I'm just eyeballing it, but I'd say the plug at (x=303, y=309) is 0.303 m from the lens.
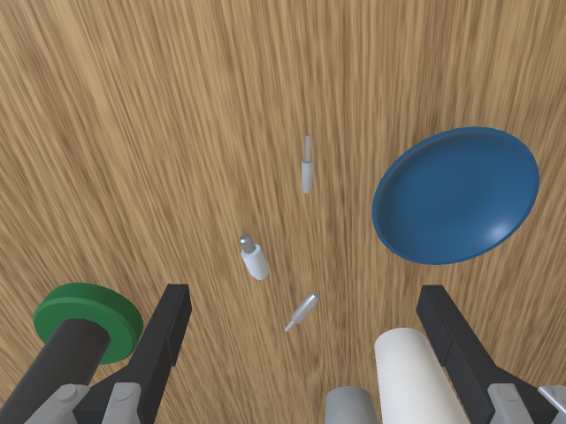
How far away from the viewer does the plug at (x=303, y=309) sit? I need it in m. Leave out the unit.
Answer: 0.305
